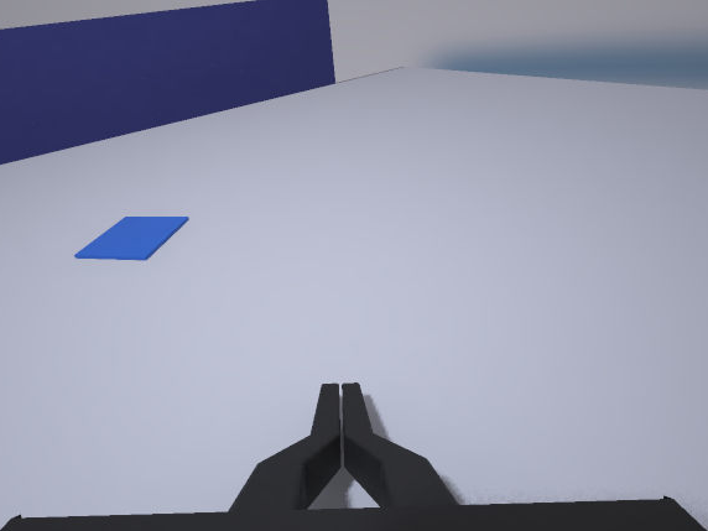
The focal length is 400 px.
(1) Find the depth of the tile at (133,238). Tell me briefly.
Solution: The camera is 22.9 cm from the tile at (133,238).
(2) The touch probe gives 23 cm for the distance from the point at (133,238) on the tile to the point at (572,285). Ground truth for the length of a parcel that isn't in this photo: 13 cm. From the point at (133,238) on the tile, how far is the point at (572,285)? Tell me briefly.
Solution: According to the information above, 23 cm.
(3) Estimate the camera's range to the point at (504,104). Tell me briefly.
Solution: Depth: 40.7 cm.
